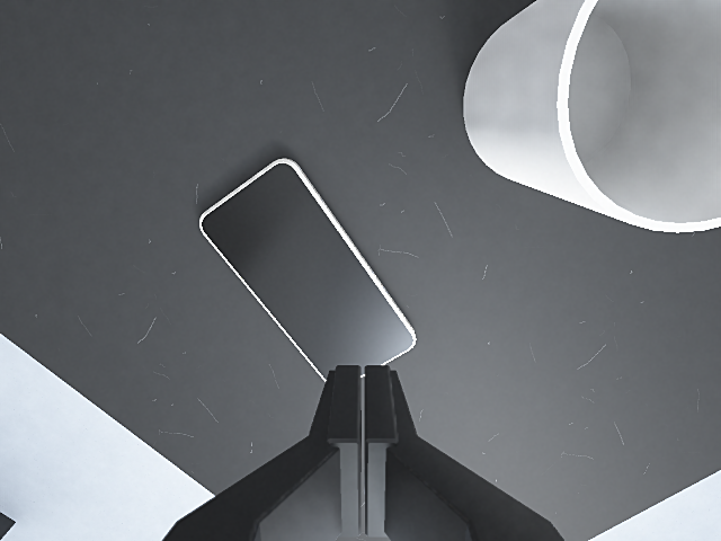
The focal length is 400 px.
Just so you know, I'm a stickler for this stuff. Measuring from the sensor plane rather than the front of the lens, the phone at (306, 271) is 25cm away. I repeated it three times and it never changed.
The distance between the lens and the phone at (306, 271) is 25cm.
